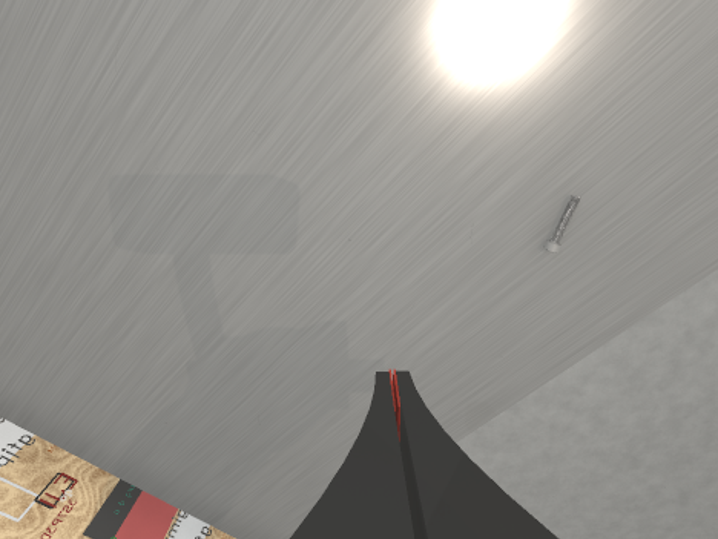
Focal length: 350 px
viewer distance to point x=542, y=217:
19 cm
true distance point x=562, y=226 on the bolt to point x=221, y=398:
24 cm
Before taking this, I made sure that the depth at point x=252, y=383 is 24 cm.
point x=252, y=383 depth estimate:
24 cm
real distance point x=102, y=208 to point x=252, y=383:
14 cm
